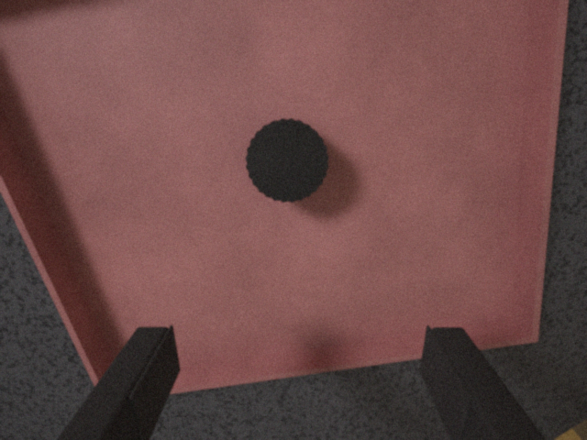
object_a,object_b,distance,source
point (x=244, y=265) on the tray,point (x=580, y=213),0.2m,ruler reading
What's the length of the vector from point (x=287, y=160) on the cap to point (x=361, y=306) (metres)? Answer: I get 0.109m.
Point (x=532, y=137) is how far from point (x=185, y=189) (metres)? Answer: I get 0.184m.
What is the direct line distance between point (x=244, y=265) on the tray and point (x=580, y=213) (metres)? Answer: I'll go with the given 0.2m.
